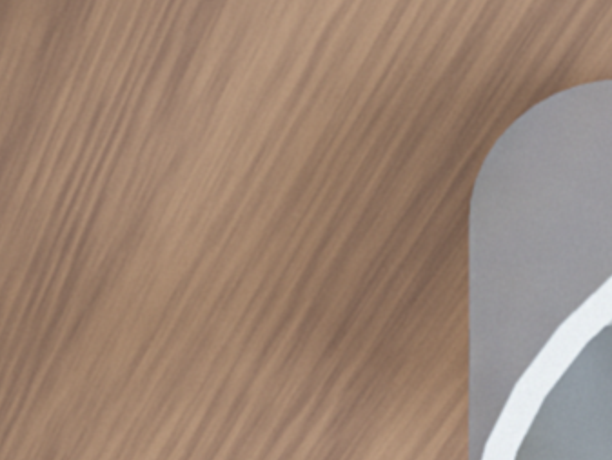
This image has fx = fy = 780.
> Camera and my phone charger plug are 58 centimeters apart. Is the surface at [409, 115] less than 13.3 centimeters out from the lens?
No
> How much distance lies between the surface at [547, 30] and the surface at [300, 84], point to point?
Approximately 5.2 centimeters
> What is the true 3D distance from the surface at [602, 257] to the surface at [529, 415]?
Approximately 1.7 centimeters
